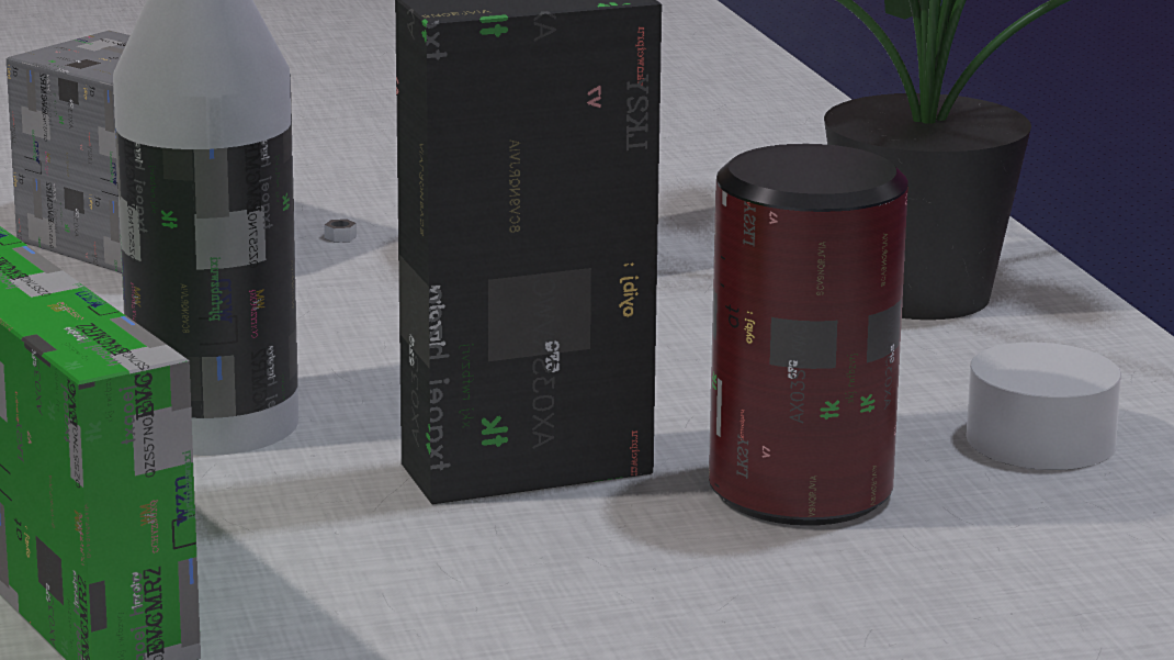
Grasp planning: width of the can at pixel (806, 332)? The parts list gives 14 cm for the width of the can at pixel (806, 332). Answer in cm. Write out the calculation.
Physical size = 14.0 cm (from the question)
So the width is 14.0 cm.
